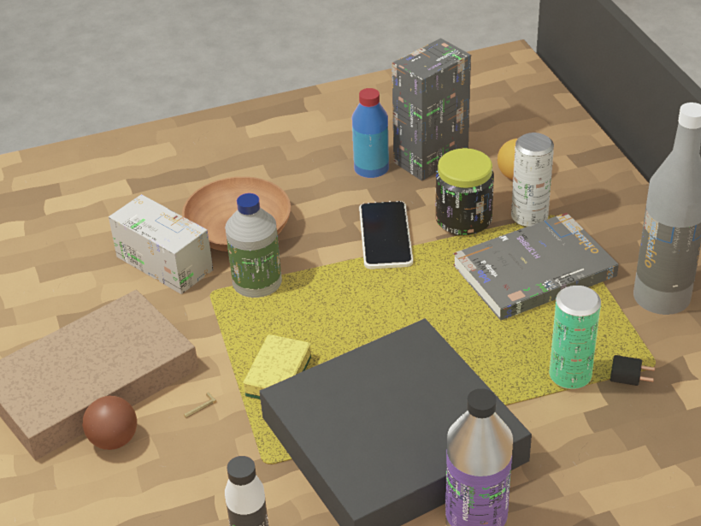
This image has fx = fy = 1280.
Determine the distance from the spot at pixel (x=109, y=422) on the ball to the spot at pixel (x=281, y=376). Close to 0.22 metres.
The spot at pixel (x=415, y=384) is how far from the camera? Around 1.54 metres.
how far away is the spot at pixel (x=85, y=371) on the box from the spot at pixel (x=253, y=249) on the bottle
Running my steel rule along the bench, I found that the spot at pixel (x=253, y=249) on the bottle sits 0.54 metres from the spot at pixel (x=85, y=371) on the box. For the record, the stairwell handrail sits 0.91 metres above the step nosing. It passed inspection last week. Using the given value, 0.54 metres.
